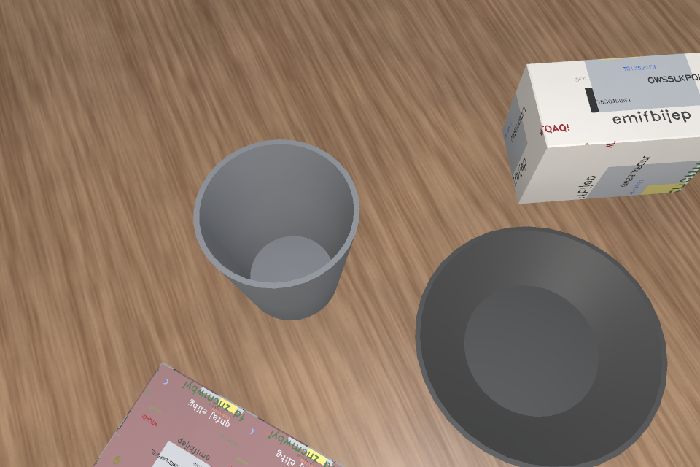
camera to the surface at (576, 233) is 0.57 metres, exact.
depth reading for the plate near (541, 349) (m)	0.521
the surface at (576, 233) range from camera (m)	0.57
